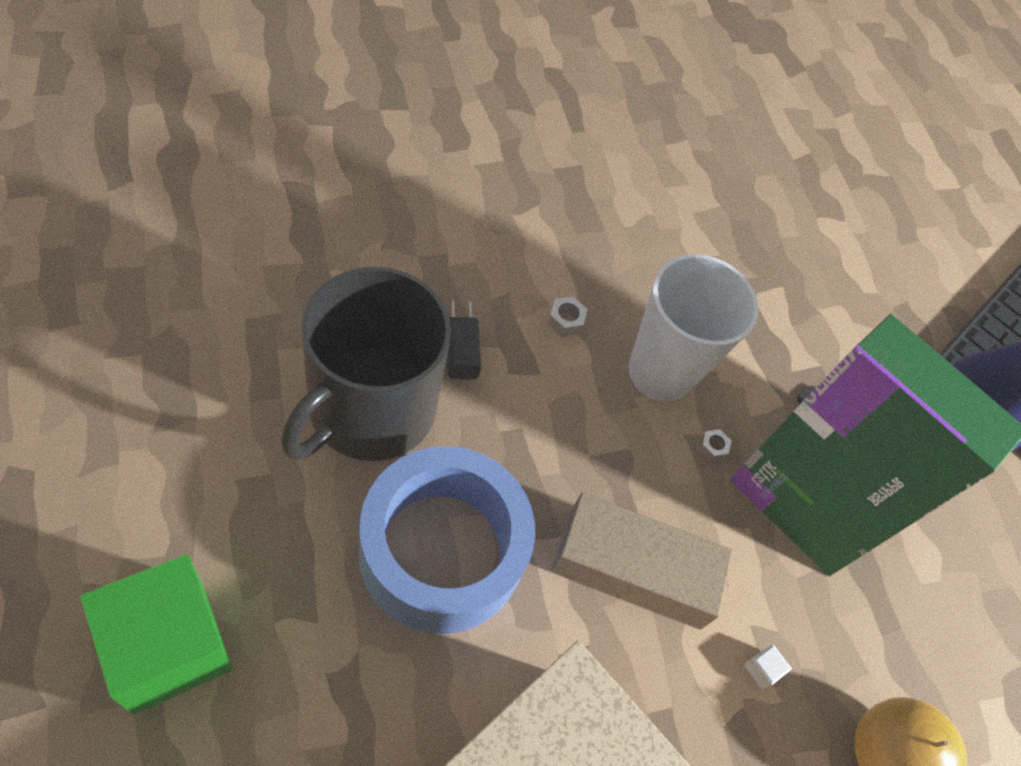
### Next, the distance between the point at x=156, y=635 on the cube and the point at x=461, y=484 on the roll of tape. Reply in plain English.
Going straight from the point at x=156, y=635 on the cube to the point at x=461, y=484 on the roll of tape covers 20 cm.

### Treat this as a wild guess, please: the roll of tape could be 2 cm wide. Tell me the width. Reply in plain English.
The true width of the roll of tape is 10 cm.

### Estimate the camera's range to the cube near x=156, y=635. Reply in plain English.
The distance from the camera to the cube near x=156, y=635 is 47 cm.

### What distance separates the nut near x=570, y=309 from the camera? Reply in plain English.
In camera coordinates, the nut near x=570, y=309 has a depth of 67 cm.

